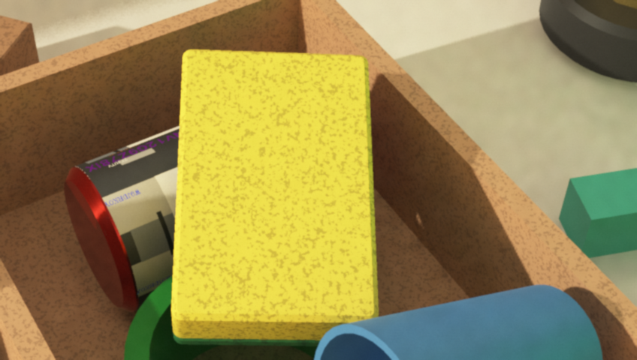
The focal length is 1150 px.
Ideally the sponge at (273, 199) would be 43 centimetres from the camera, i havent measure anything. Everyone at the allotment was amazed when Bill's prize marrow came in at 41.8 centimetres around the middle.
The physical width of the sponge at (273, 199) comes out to 7.3 centimetres.
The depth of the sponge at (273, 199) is 42.6 centimetres.
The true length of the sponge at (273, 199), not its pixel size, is 11.5 centimetres.
